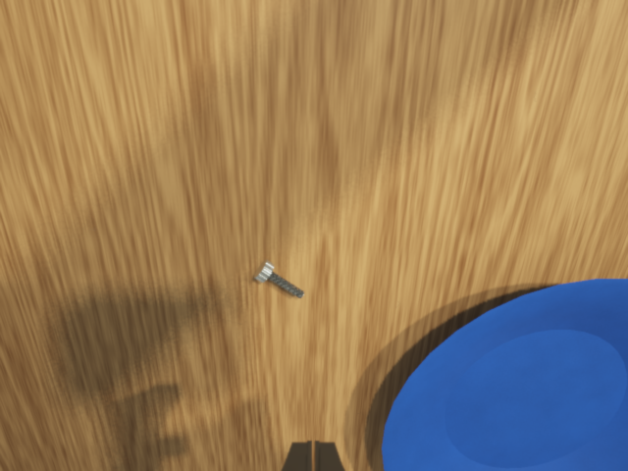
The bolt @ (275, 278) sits 16.5 cm from the camera.
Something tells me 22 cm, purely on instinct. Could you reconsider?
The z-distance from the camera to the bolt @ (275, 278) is 16.5 cm.
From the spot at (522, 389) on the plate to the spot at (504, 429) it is 2.9 cm.
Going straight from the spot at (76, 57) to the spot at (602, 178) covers 21.4 cm.
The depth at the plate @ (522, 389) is 20.1 cm.
